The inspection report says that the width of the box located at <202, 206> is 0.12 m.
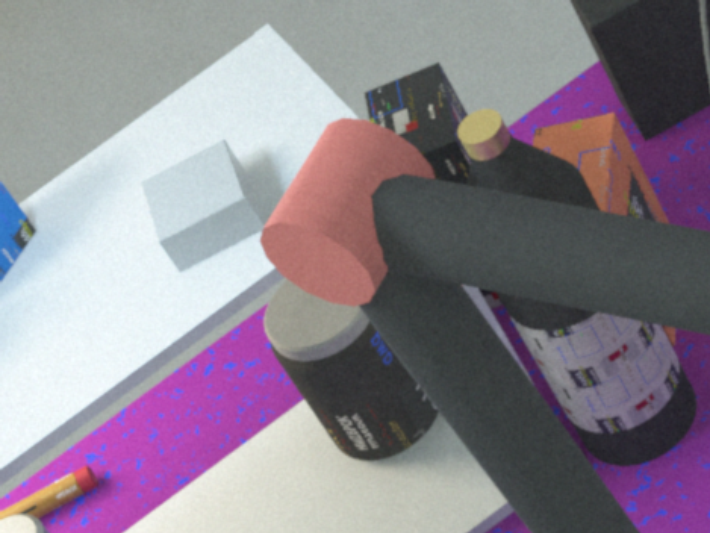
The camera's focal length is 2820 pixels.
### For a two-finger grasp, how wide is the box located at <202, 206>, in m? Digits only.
0.12

